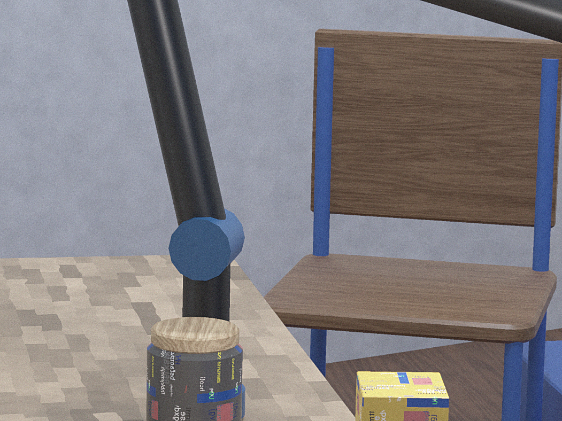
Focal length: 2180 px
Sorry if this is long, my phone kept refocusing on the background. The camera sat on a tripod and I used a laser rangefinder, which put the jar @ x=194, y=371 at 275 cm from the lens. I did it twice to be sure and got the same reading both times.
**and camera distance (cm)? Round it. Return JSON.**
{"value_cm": 275}

